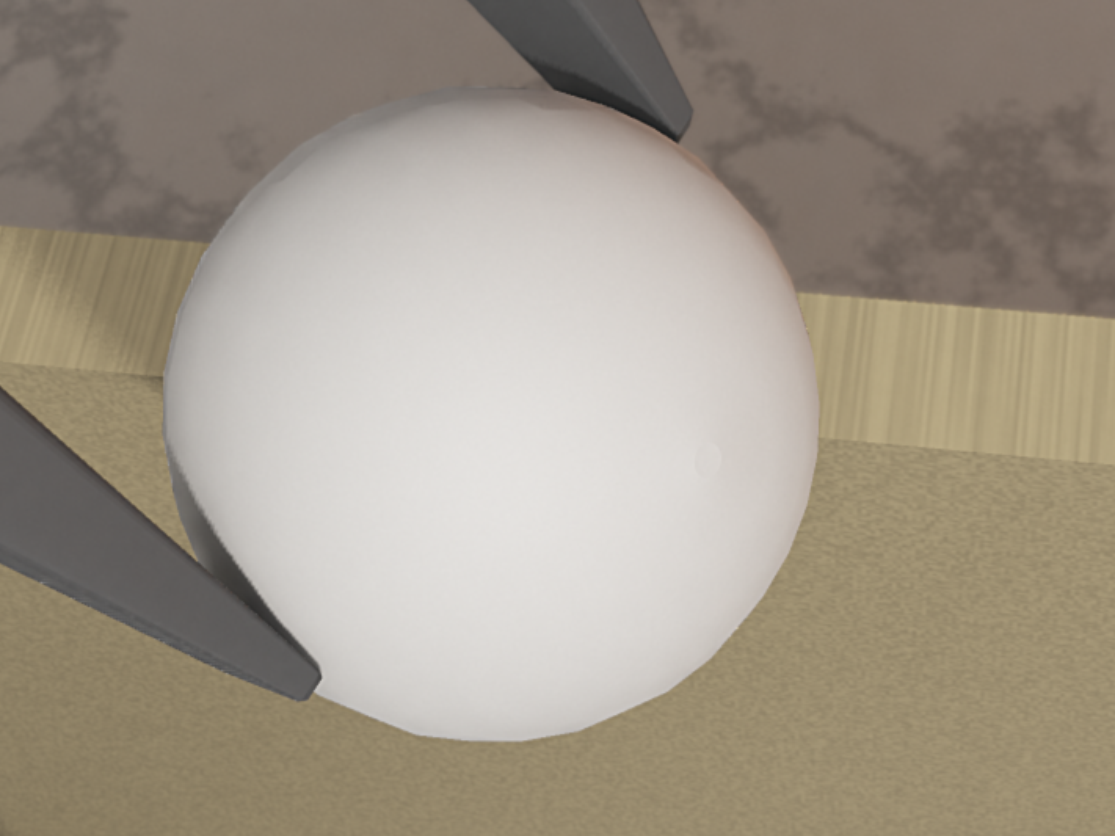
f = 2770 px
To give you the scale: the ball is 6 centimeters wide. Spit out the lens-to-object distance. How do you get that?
Actual span = 6.0 cm (from the question)
Edges: (262, 618), (733, 197)
Span in pixels = sqrt((733 - 262)^2 + (618 - 197)^2) = 632 px
Distance = focal length * actual span / span in pixels = 2770 * 6.0 / 632 = 26.3 cm
